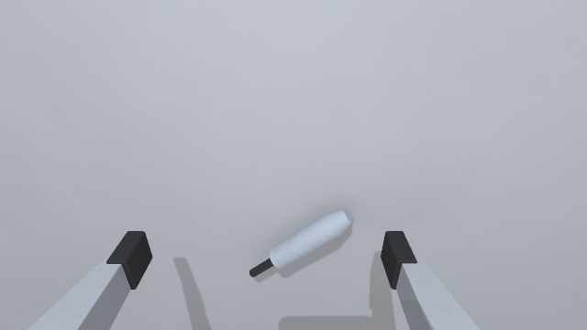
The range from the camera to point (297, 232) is 0.132 metres.
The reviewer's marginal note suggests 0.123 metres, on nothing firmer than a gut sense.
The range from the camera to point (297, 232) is 0.132 metres.
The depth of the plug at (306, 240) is 0.125 metres.
